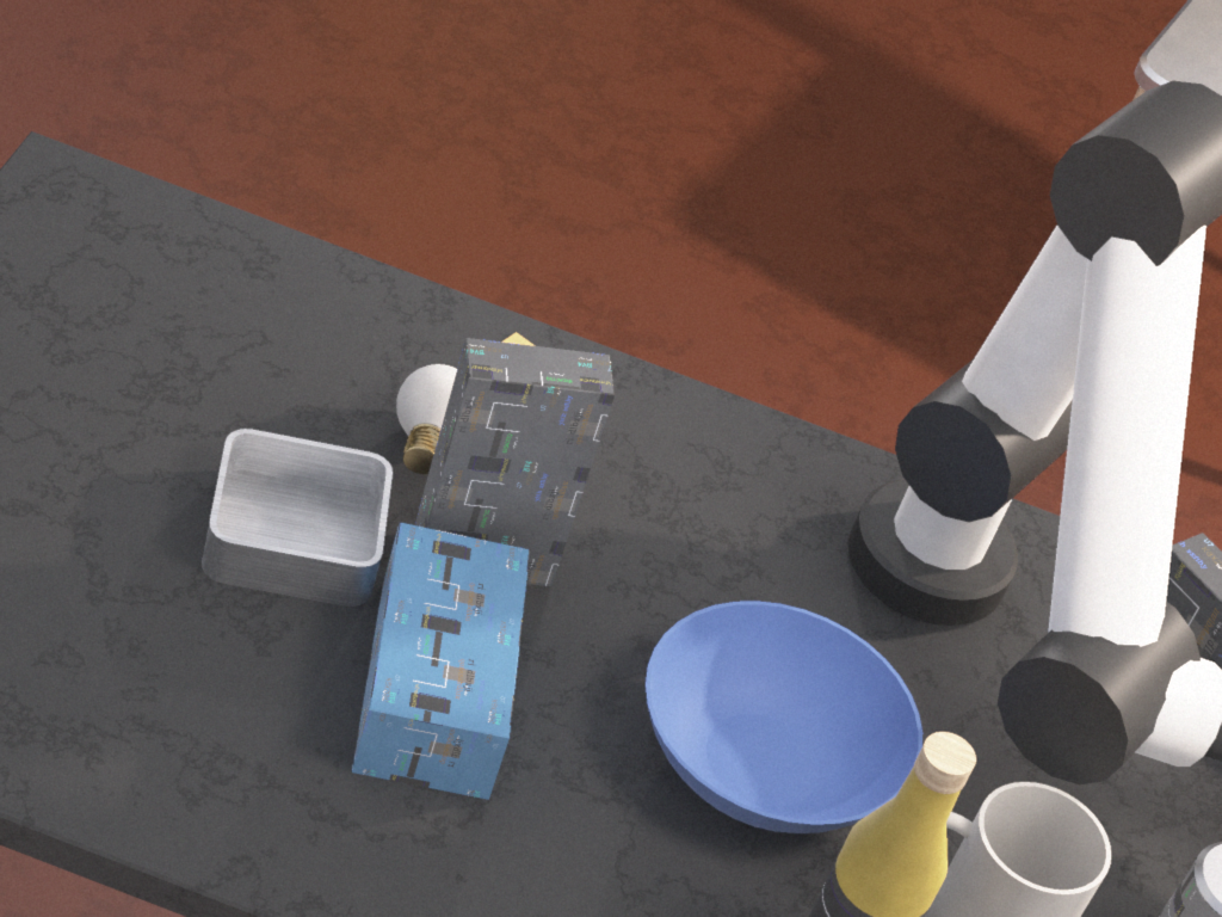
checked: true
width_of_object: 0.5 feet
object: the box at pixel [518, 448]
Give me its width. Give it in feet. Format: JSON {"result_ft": 0.5}
